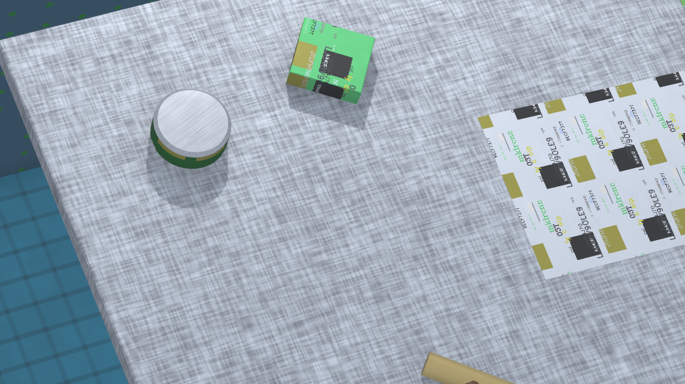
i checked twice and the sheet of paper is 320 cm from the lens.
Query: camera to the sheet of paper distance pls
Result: Relative to the camera, the sheet of paper sits at a depth of 320 cm.
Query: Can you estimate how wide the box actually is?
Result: The span of the box from edge to edge is 10 cm.
